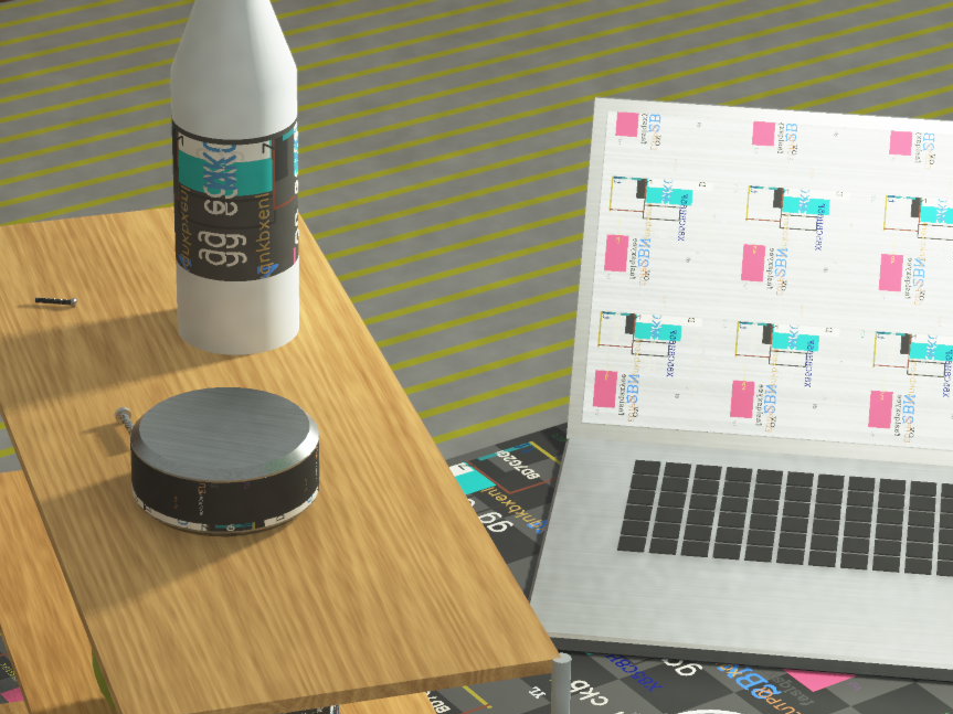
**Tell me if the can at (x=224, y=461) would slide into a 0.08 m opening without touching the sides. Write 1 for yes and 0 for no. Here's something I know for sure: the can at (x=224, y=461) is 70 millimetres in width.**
1

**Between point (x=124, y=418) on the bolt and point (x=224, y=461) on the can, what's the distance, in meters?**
0.09 m

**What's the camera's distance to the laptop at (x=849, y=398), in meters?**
The camera is 1.99 m from the laptop at (x=849, y=398).

